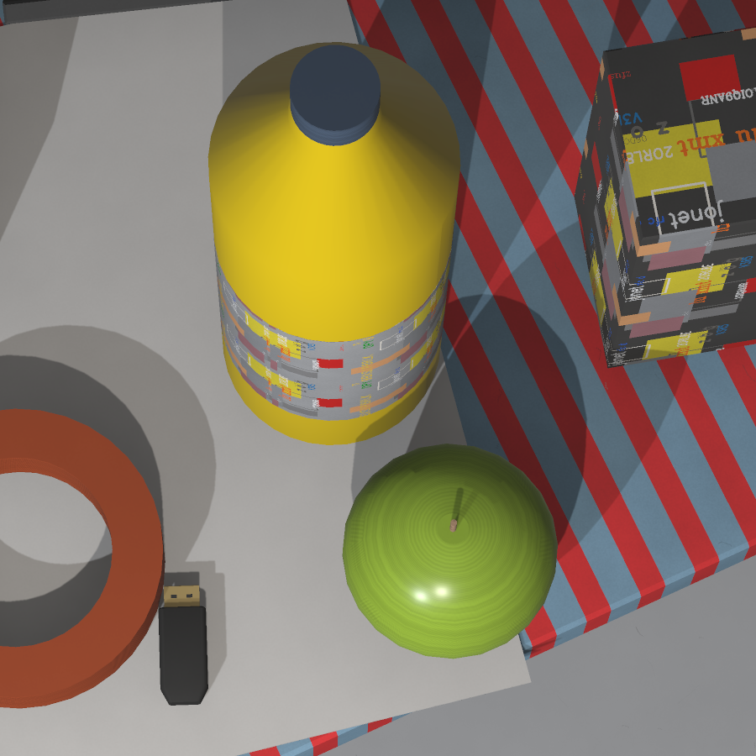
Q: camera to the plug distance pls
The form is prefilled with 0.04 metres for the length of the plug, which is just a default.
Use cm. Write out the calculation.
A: True span ≈ 4.7 cm
Edge pixels: (181, 585), (184, 704)
Span in pixels = √((184 - 181)² + (704 - 585)²) = 119 px
Focal length ≈ 4120 px
Distance = focal length × true span / span in pixels = 4120 × 4.7 / 119 = 162.7 cm
